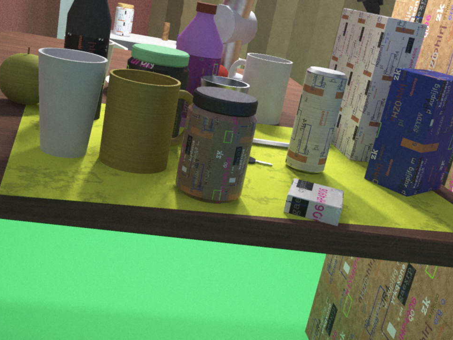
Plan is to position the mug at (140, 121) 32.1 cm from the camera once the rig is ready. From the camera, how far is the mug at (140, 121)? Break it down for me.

Physical size ≈ 7.8 cm
Endpoints: (103, 117), (173, 126)
Apparent size = √((173 − 103)² + (126 − 117)²) = 71 px
Focal length ≈ 580 px
Depth = focal length × physical size ÷ apparent size = 580 × 7.8 ÷ 71 = 63.7 cm
